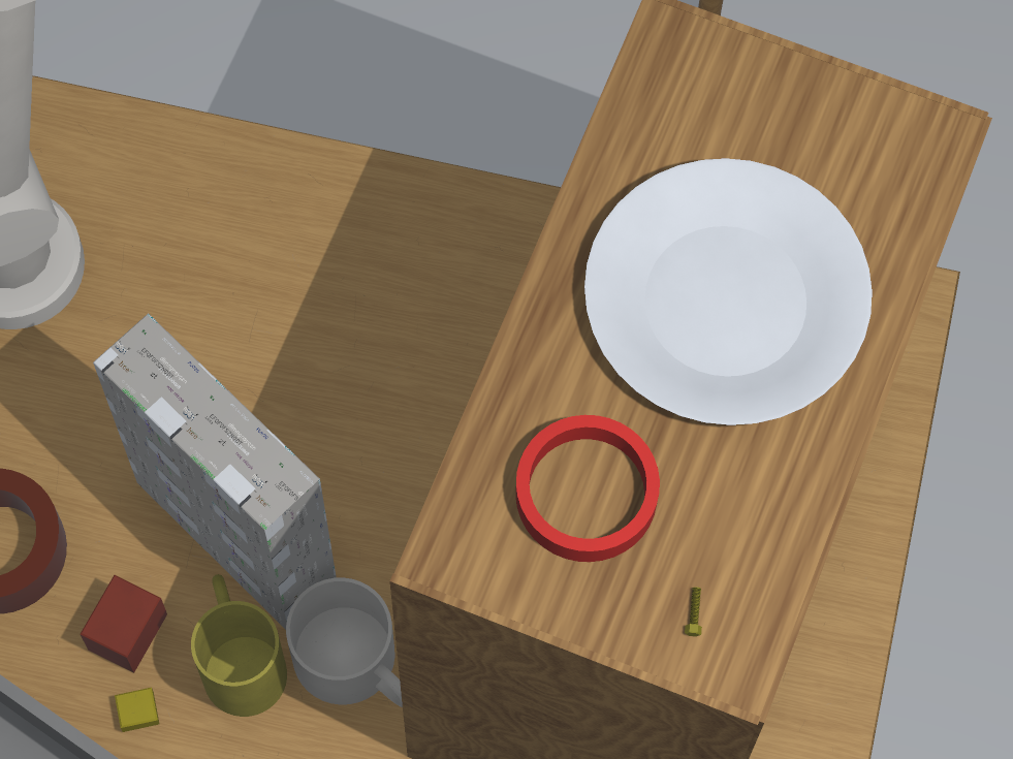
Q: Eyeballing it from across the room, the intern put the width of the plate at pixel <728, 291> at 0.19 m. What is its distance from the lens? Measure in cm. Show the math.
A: Real size: about 19.0 cm
Edge pixels: (585, 277), (871, 305)
Size in the image = sqrt((871 - 585)^2 + (305 - 277)^2) = 287 px
Focal length: about 2750 px
Depth = focal length * real size / size in the image = 2750 * 19.0 / 287 = 182.1 cm
